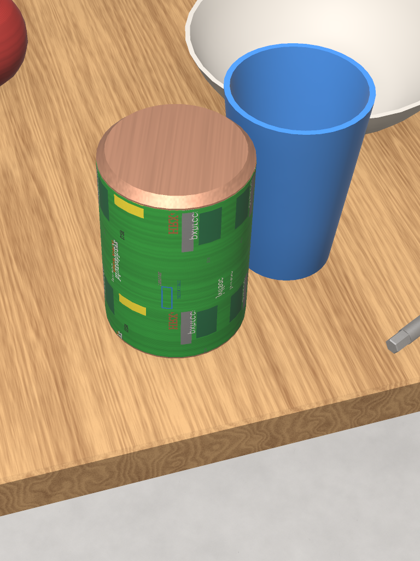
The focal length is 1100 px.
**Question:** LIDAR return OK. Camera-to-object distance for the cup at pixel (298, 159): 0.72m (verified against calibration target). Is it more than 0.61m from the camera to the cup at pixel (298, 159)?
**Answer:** yes

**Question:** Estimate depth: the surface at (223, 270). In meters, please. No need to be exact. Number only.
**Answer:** 0.71

